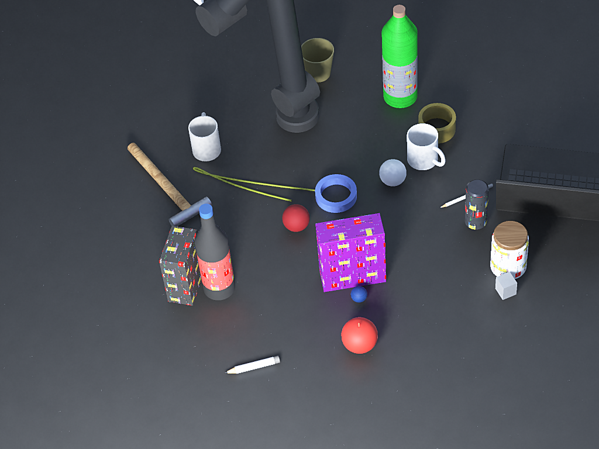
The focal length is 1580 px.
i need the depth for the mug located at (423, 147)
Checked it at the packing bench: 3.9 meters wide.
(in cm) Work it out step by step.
3.9 meters can't be right, so I'll go by the picture.
Physical span ≈ 7.7 cm
Opposite edges: (407, 150), (437, 143)
Apparent span = √((437 − 407)² + (150 − 143)²) = 31 px
Distance from the camera = focal length × physical span / apparent span = 1580 × 7.7 / 31 = 392.5 cm
